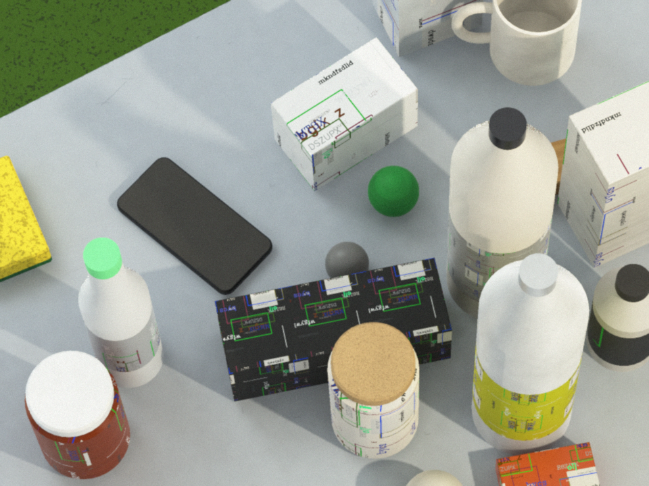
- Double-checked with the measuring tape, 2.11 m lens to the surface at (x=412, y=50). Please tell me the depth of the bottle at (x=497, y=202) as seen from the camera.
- 1.81 m.
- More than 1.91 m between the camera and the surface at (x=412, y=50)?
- Yes.
